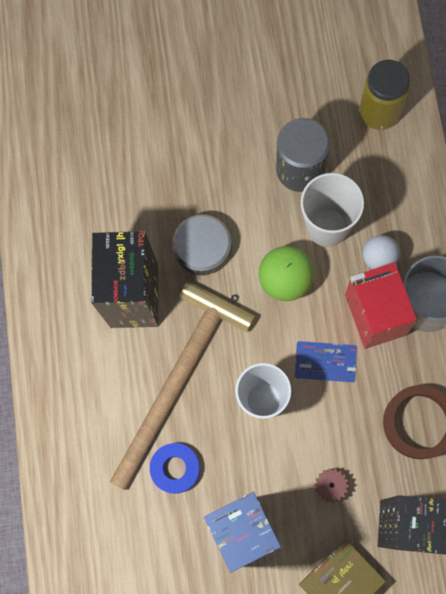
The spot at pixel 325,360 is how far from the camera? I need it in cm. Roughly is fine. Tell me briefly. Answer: Depth: 140 centimeters.
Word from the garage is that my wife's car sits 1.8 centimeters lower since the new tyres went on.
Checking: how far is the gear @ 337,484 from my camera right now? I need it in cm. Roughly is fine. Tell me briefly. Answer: Somewhere near 133 centimeters.
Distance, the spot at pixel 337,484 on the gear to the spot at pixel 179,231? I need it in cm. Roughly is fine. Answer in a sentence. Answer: I'd say 42 centimeters.
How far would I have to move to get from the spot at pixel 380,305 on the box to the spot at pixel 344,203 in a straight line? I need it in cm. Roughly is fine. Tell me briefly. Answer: Straight line: 18 centimeters.
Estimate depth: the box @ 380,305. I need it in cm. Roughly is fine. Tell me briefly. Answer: 130 centimeters or so.
